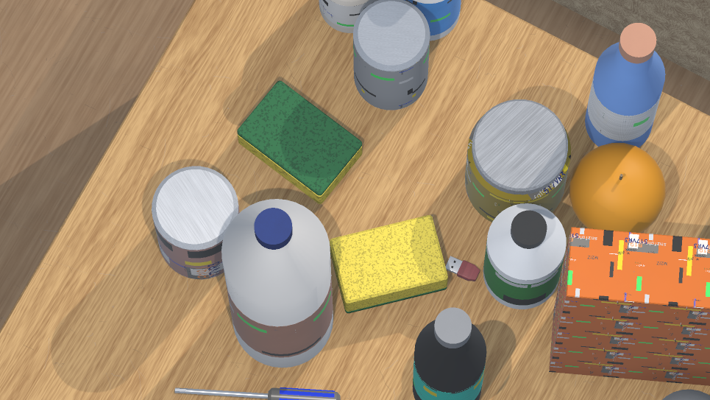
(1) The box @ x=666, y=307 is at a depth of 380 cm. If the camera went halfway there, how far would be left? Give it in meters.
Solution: 1.9 m
